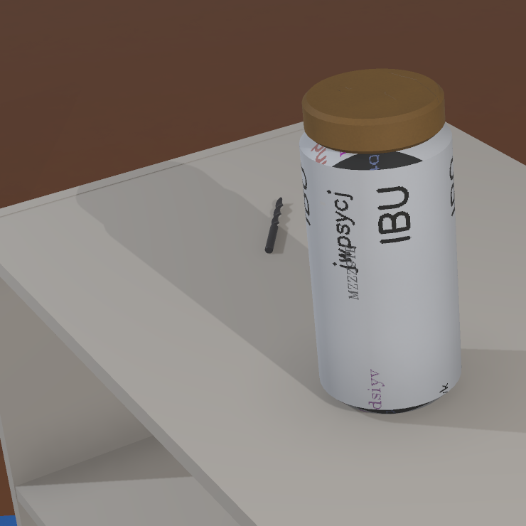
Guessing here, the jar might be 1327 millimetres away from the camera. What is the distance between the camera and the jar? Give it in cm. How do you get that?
Physical size ≈ 14.5 cm
Edge pixels: (372, 69), (388, 413)
Apparent size = √((388 - 372)² + (413 - 69)²) = 344 px
Focal length ≈ 1690 px
Depth = focal length · physical size / apparent size = 1690 · 14.5 / 344 = 71.2 cm
